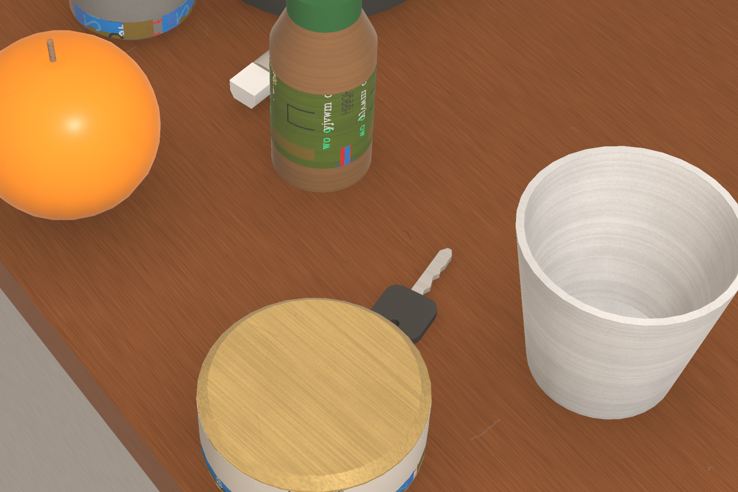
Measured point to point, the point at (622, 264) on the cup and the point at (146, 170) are 19.7 cm apart.
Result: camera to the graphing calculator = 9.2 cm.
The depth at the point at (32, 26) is 71.1 cm.
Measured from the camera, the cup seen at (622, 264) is 60 cm away.
